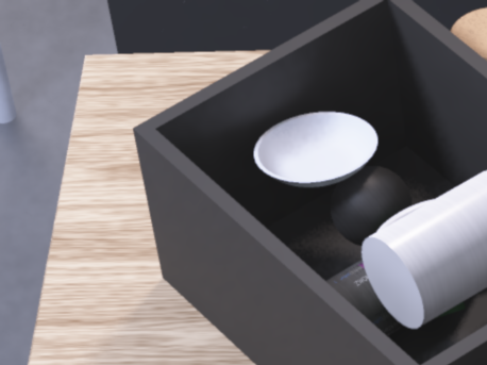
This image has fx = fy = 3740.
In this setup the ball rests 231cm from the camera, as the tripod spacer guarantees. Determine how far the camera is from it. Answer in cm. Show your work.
Depth = 231.0 cm (your figure)
No estimate is needed, so the answer is 231.0 cm.
